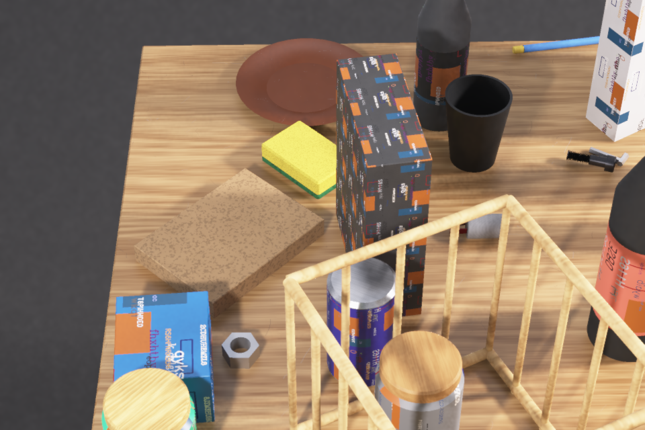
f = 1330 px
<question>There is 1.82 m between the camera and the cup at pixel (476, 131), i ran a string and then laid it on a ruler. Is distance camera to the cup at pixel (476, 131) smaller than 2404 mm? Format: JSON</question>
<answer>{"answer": true}</answer>
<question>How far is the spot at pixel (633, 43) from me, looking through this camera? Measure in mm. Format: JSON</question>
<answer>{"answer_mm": 1809}</answer>
